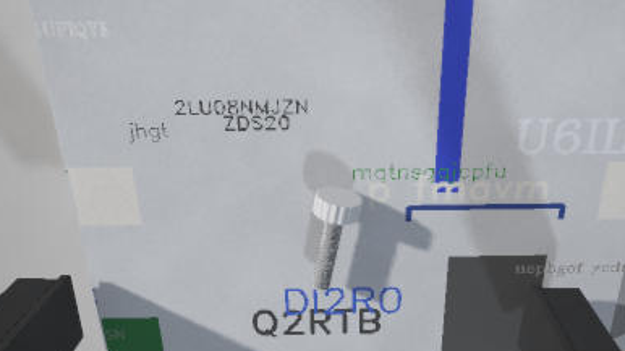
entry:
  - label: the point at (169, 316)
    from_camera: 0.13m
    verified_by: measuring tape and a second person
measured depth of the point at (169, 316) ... 0.13m.
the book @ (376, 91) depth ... 0.107m.
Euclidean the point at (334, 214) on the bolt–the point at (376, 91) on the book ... 0.026m.
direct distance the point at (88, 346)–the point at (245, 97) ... 0.111m.
